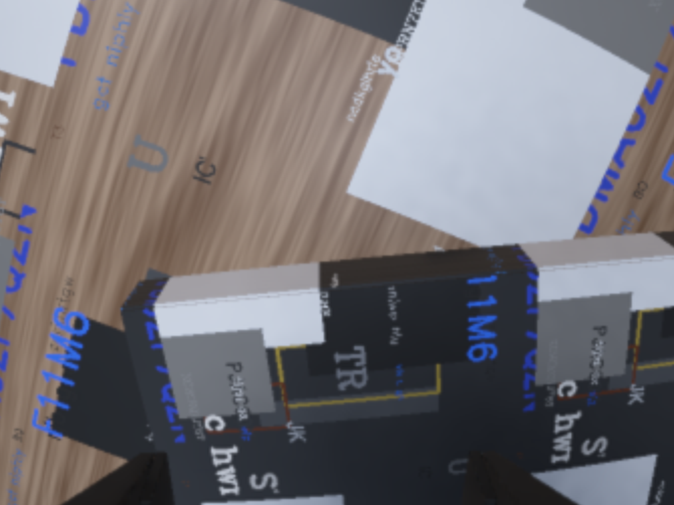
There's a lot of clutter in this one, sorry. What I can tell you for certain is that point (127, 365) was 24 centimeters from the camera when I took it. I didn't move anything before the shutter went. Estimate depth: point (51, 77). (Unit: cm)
The depth is 20.5 cm.

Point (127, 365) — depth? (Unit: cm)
The stated value is 24 cm.

